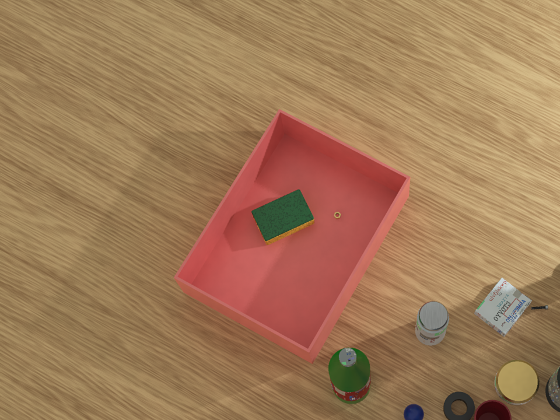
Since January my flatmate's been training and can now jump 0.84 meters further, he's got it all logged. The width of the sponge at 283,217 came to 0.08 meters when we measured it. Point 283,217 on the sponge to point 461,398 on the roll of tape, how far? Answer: 0.52 meters
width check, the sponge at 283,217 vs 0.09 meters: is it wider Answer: no
